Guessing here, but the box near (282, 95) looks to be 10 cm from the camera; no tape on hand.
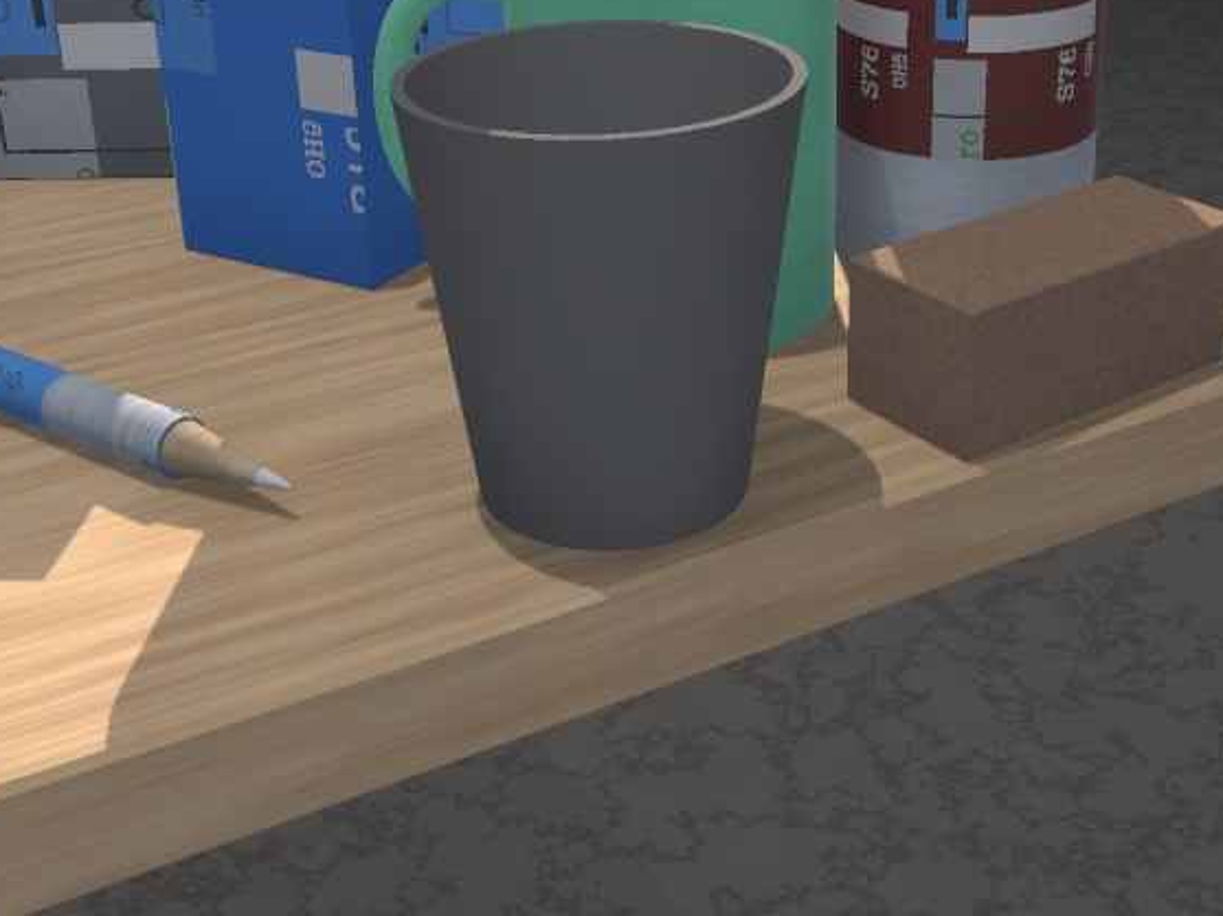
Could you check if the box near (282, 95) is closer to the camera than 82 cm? yes
